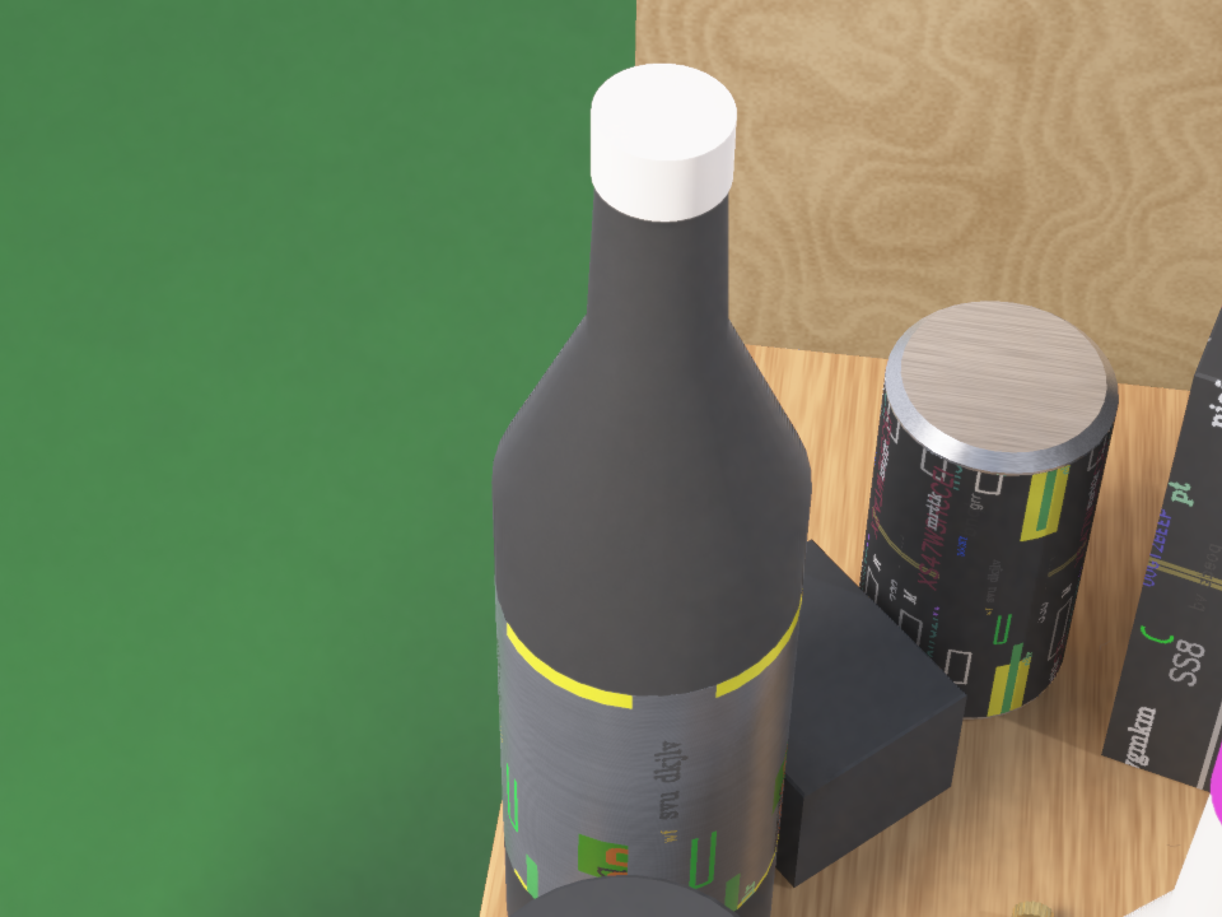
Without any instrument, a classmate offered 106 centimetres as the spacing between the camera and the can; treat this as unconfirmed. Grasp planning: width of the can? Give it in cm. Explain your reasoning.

Depth ~ 79.5 cm
Edge pixels: (871, 485), (1090, 532)
Apparent size = sqrt((1090 - 871)**2 + (532 - 485)**2) = 224 px
Focal length ~ 2770 px
True size = depth * apparent size / focal length = 79.5 * 224 / 2770 = 6.4 cm
